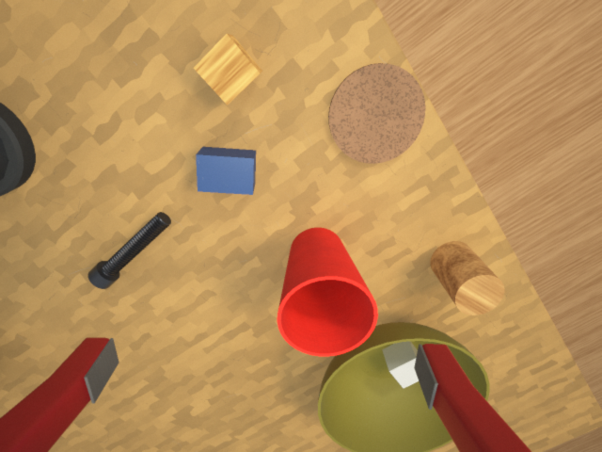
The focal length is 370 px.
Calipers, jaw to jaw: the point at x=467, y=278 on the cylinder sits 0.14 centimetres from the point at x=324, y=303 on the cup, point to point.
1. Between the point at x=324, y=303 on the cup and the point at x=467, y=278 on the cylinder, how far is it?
That 0.14 centimetres doesn't fit this picture. I'd estimate 13.2 centimetres.
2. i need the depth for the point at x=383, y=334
That's 36 centimetres.
